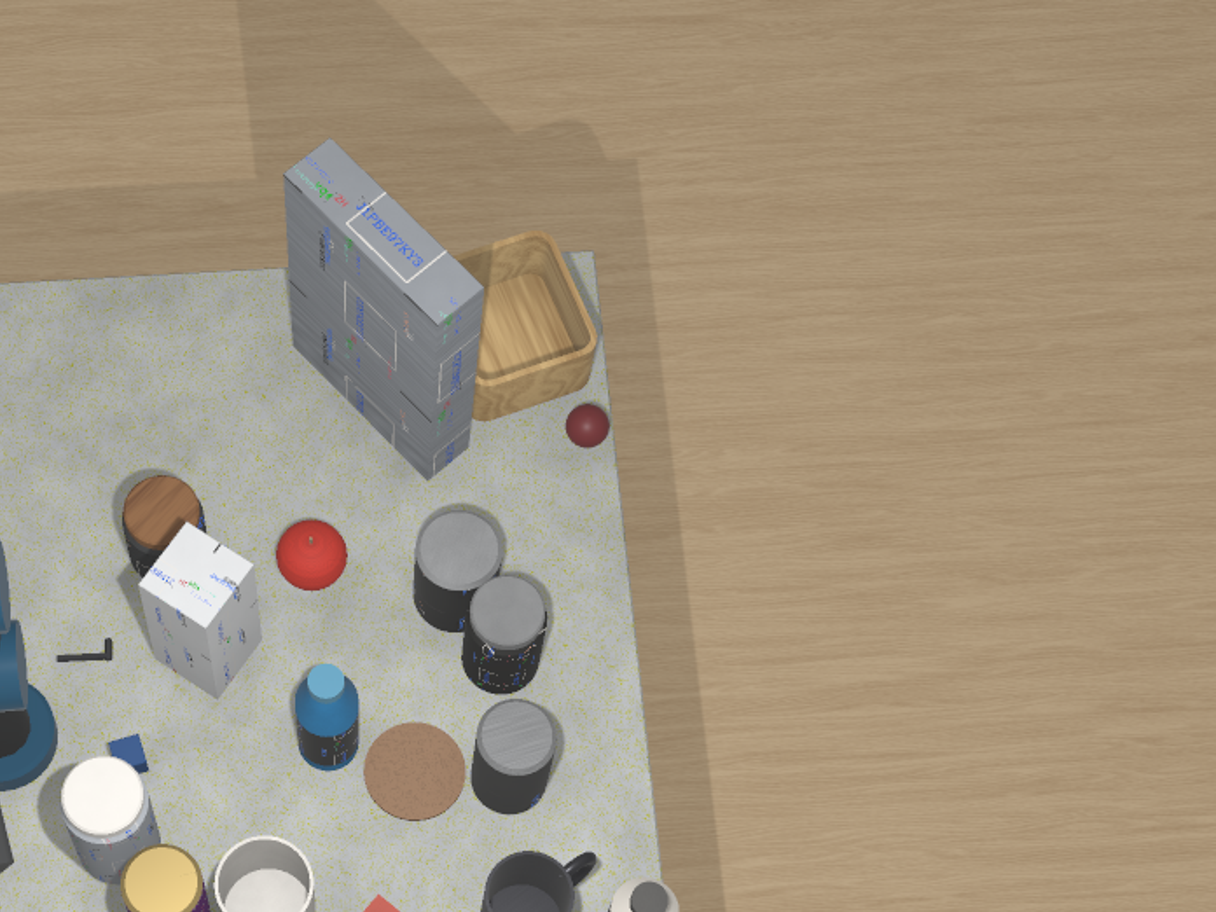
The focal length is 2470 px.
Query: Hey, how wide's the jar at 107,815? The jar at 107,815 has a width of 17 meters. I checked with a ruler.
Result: Roughly 0.07 meters. The 17 meters figure must have the wrong number or unit.
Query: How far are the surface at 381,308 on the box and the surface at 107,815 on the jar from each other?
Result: 0.47 meters
